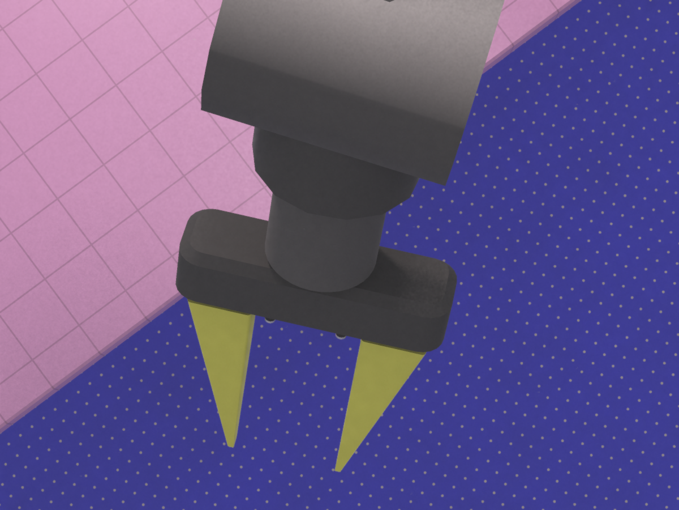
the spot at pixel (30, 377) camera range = 140.8 centimetres
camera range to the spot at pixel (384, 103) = 81.4 centimetres
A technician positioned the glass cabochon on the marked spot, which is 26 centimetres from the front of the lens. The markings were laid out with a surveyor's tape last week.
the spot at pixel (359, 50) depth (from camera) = 80.9 centimetres
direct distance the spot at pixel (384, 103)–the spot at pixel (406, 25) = 3.2 centimetres
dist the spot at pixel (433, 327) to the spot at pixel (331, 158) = 12.2 centimetres
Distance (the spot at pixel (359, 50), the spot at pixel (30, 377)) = 65.9 centimetres
